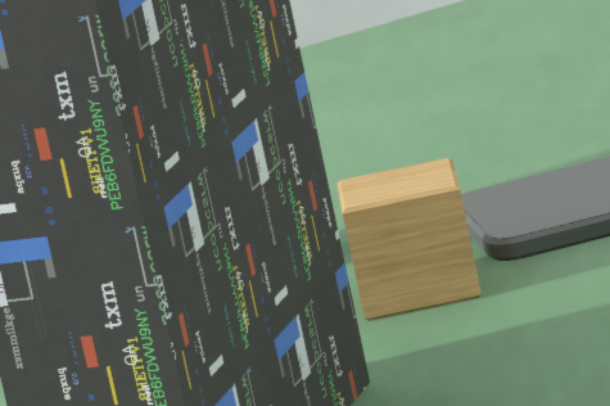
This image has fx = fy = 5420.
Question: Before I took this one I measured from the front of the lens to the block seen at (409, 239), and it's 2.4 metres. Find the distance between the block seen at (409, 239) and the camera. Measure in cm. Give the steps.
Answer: Depth ≈ 240.0 cm, as given
No estimate is needed, so the answer is 240.0 cm.
